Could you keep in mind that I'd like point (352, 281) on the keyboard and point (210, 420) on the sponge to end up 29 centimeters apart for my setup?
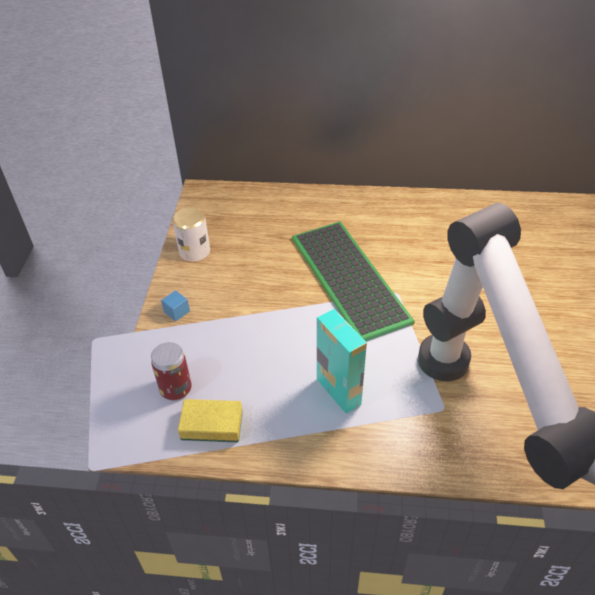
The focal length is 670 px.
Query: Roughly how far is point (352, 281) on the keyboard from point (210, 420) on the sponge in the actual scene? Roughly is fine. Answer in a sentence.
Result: A straight line from point (352, 281) on the keyboard to point (210, 420) on the sponge would be 47 centimeters long.
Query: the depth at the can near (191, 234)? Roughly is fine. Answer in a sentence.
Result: The can near (191, 234) is at a depth of 150 centimeters.
